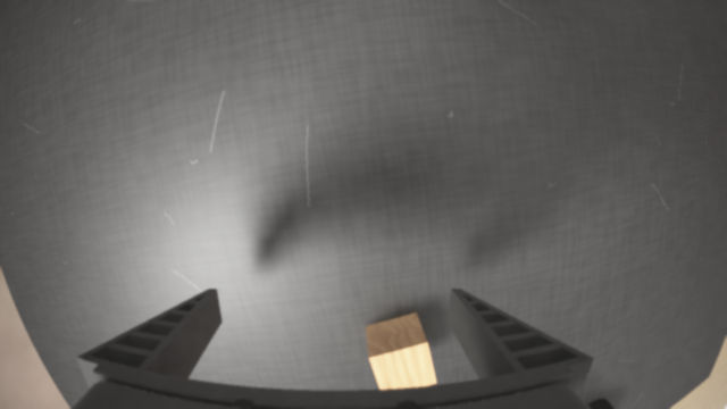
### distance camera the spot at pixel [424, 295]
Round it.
16 cm

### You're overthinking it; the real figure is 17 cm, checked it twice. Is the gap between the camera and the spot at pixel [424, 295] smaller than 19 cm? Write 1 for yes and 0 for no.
1

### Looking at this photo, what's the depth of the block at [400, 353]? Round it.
14 cm

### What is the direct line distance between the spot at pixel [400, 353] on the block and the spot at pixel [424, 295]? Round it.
4 cm

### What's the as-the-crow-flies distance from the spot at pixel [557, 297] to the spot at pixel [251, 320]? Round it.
18 cm

